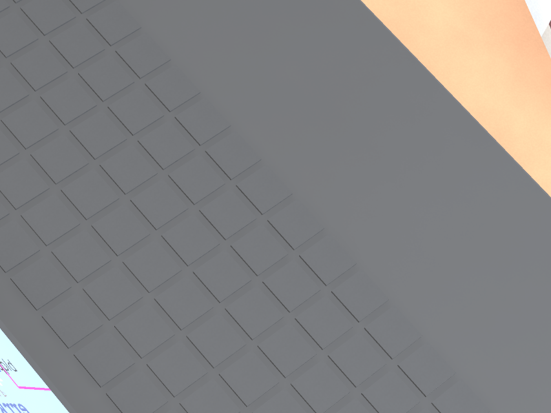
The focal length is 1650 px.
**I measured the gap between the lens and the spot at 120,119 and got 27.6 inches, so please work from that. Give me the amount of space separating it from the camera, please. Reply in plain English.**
The depth is 27.6 inches.

